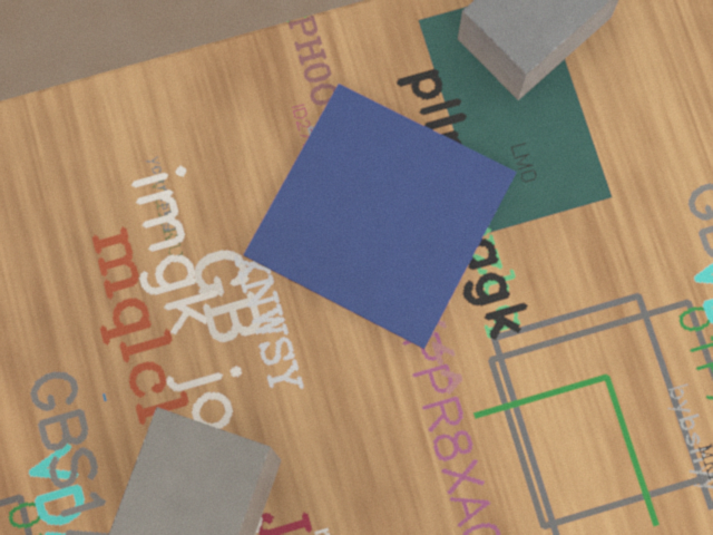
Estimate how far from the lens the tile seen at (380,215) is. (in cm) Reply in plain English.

Seen from the camera, the tile seen at (380,215) lies at a depth of 52.8 centimetres.

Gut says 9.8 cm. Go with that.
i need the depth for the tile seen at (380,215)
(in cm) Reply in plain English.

Seen from the camera, the tile seen at (380,215) lies at a depth of 52.8 centimetres.

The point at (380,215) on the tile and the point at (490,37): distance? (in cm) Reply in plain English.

Measured in 3D, the distance from the point at (380,215) on the tile to the point at (490,37) is 7.9 centimetres.

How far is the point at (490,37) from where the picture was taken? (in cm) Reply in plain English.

The point at (490,37) is at a depth of 51.5 centimetres.

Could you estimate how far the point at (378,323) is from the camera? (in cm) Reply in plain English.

The scene depth at the point at (378,323) is 51.9 centimetres.

